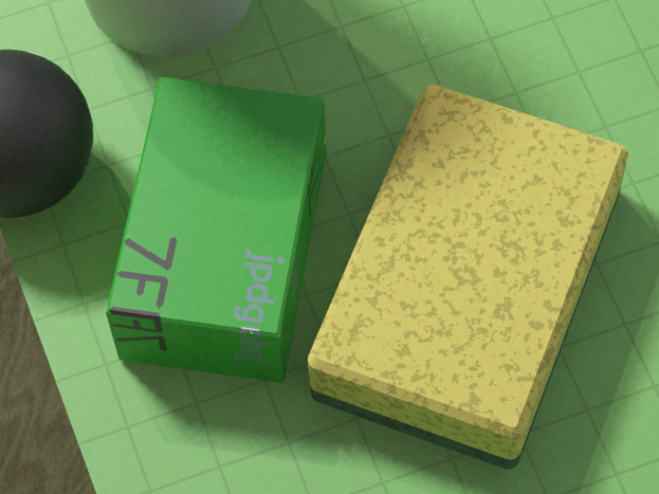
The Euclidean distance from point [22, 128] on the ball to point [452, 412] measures 5.1 inches.
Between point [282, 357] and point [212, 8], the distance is 4 inches.
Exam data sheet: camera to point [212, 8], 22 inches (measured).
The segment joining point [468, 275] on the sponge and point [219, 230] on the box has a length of 2.5 inches.
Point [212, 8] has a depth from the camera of 22 inches.
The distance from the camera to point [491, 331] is 20.1 inches.
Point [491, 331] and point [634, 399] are 1.8 inches apart.
